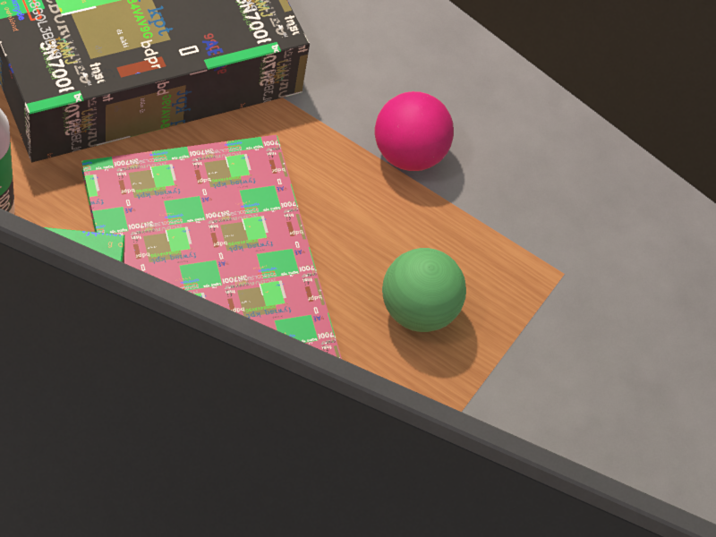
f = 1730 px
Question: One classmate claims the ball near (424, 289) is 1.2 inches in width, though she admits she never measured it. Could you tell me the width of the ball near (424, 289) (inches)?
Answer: I'd say 2.2 inches.

